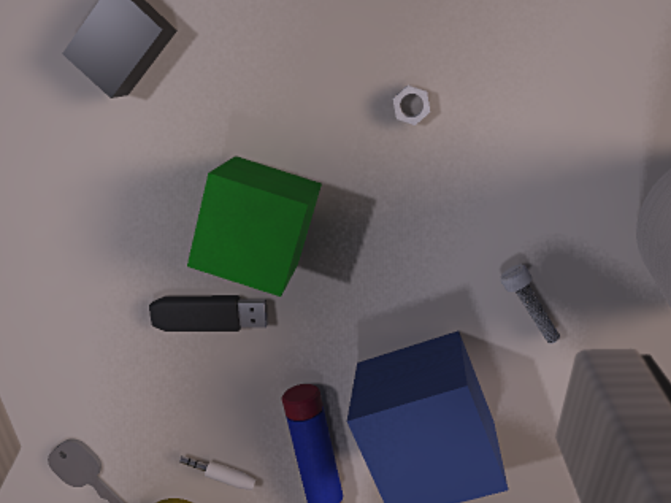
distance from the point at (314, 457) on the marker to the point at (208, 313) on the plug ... 7.9 cm
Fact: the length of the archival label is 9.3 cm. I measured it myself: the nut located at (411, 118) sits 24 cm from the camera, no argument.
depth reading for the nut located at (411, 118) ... 24 cm
